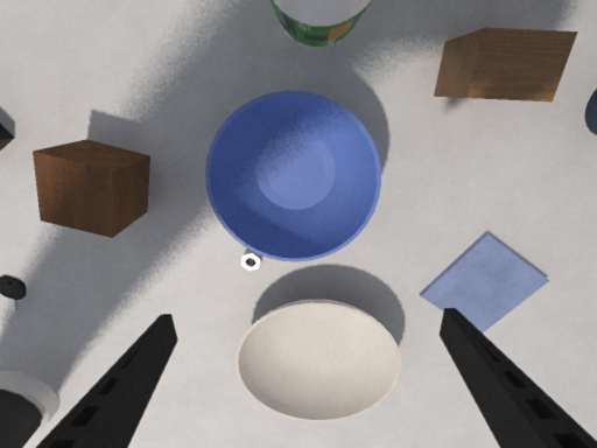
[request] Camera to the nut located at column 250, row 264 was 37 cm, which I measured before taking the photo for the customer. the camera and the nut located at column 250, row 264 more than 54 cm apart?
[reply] No
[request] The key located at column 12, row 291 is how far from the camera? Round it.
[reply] 40 cm
